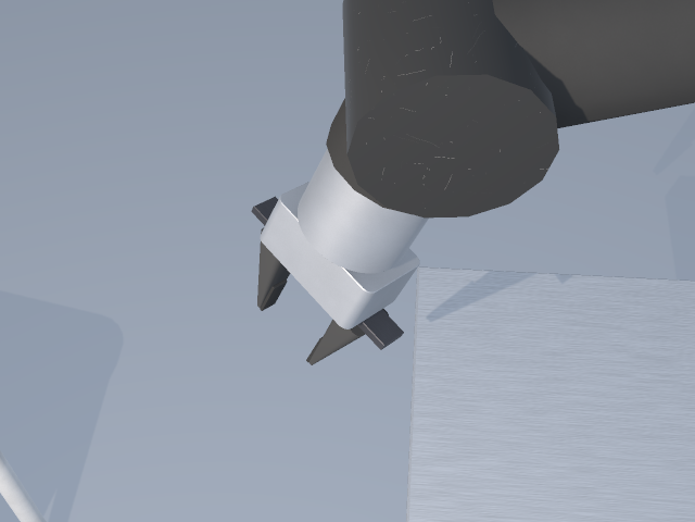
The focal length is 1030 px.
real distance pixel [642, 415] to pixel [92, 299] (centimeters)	116
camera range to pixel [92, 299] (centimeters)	176
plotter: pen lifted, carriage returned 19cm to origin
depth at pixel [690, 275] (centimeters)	177
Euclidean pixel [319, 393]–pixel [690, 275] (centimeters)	67
